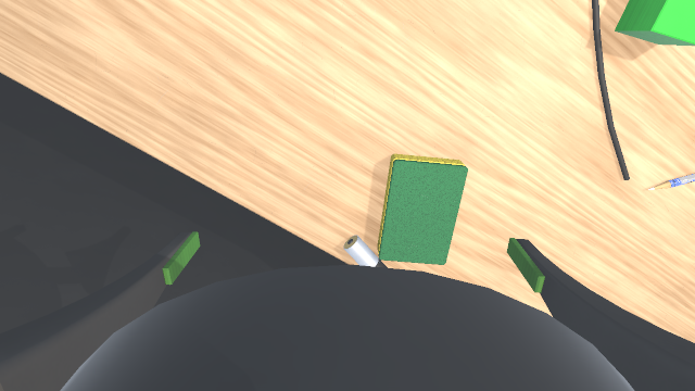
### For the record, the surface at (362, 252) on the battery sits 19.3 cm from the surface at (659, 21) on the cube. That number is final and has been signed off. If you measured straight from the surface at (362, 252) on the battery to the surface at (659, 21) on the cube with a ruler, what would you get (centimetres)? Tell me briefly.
19.3 cm, as you mentioned.

